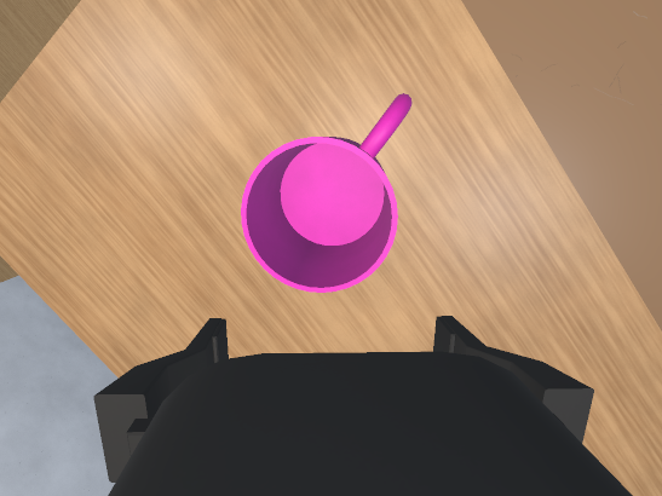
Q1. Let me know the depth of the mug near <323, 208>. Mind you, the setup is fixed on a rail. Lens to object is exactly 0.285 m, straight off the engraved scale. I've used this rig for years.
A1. 0.285 m.

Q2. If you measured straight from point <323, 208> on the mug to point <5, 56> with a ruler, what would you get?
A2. Approximately 1.393 m.

